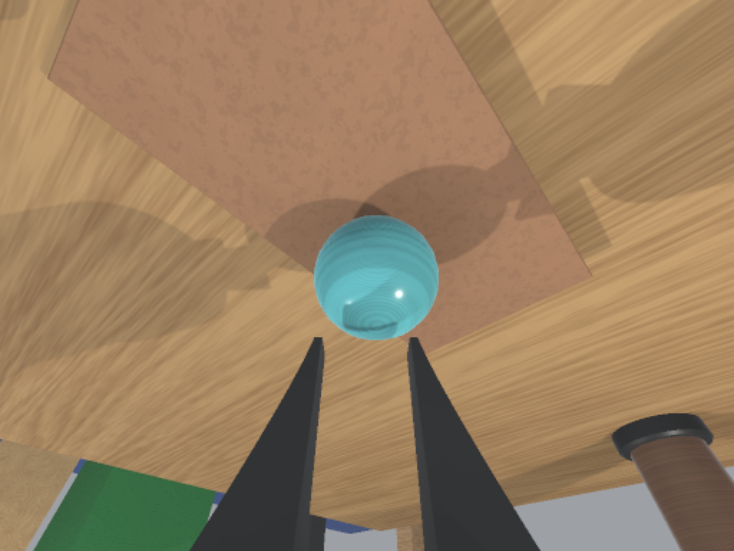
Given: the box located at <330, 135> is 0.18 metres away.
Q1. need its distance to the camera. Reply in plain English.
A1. 0.18 metres, as you mentioned.

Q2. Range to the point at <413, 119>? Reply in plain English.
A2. That's 0.17 metres.

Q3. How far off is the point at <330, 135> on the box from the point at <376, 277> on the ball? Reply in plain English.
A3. Straight line: 0.08 metres.

